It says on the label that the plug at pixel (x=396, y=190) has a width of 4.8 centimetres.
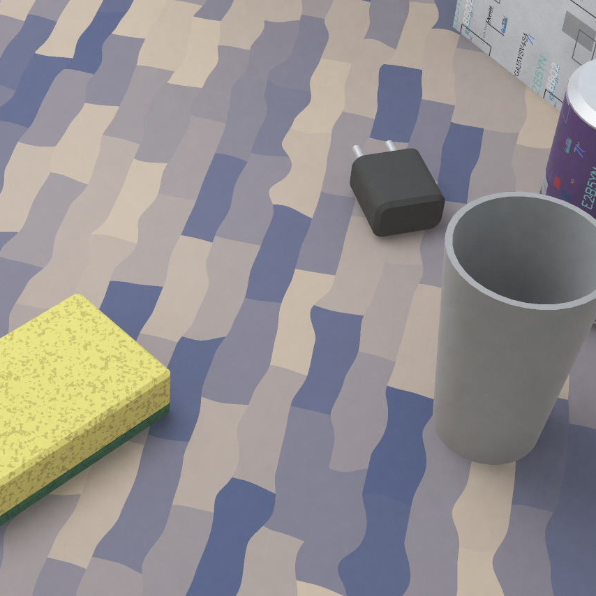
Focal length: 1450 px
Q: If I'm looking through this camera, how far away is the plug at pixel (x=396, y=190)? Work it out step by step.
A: True span = 4.8 cm, as given
Endpoints: (359, 204), (428, 169)
Span in the image = √((428 − 359)² + (204 − 169)²) = 77 px
Distance from the camera = focal length × true span / span in the image = 1450 × 4.8 / 77 = 90.4 cm
